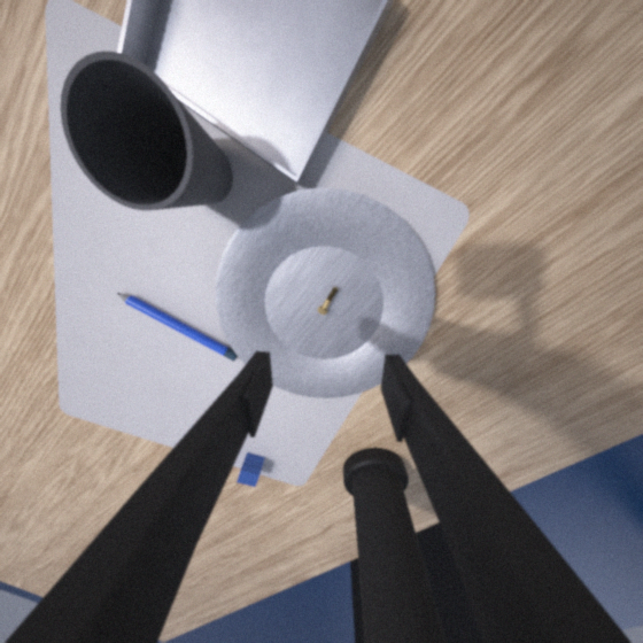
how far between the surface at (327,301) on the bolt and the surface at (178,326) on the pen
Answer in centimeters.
16.2 centimeters

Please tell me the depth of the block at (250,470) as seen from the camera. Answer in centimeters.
30.6 centimeters

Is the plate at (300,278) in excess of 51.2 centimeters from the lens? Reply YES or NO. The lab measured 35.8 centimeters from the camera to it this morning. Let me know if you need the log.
NO

